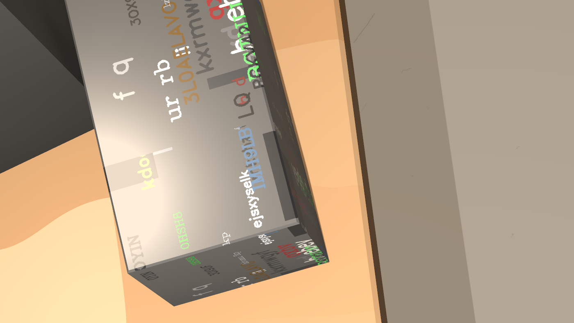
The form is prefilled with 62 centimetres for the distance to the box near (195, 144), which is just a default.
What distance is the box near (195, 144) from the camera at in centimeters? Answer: Roughly 64.5 centimeters
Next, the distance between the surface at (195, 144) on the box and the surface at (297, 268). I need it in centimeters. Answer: Roughly 8.2 centimeters
